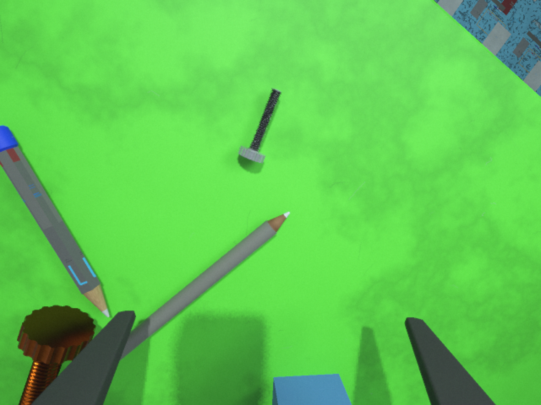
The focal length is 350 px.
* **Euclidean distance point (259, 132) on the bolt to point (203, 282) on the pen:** 7 centimeters
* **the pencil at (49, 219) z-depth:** 15 centimeters
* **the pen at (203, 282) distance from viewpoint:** 16 centimeters
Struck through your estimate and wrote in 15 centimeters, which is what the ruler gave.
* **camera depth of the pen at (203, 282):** 15 centimeters
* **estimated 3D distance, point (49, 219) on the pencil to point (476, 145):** 18 centimeters
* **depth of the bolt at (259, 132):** 14 centimeters
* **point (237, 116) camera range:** 14 centimeters
